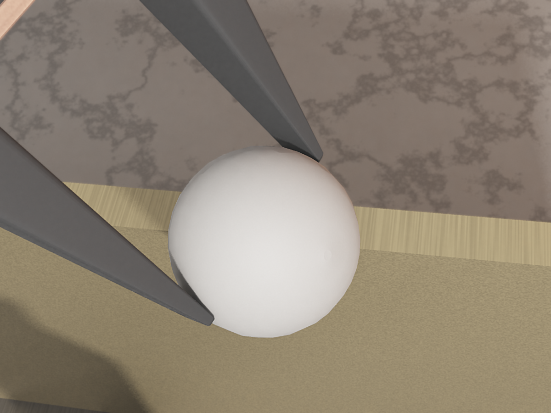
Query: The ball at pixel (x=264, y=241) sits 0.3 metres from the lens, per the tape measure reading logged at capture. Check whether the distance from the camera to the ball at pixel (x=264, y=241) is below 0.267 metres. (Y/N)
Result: N
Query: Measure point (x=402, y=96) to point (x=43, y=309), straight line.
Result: 1.54 metres
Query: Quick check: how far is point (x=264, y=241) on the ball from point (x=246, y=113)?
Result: 1.69 metres
